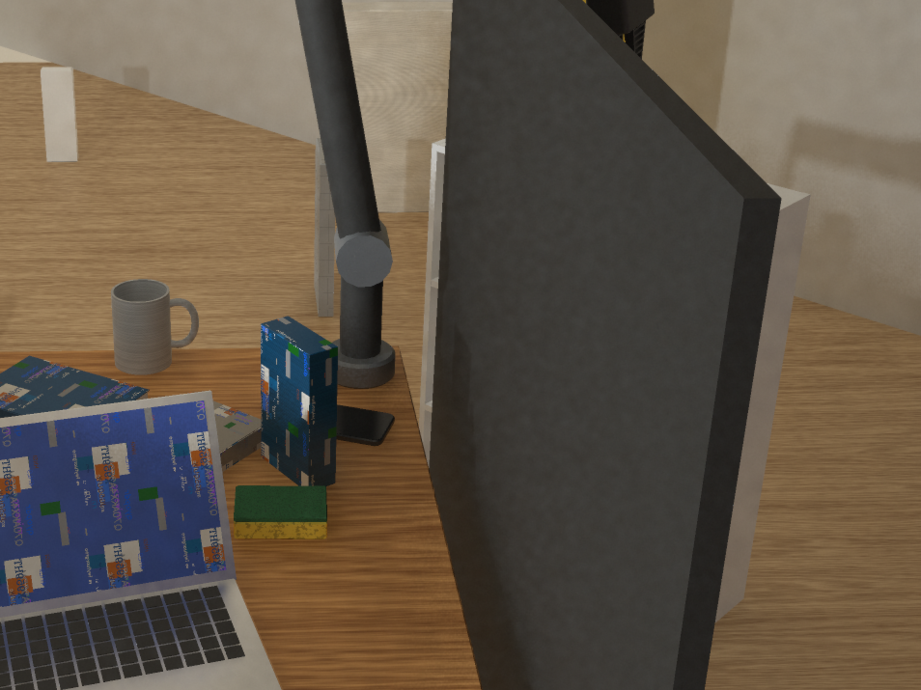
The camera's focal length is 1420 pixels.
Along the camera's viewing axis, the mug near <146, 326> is 1.8 m out.
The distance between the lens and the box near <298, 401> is 1.54 m.
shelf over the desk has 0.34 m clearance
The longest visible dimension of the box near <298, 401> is 0.18 m.
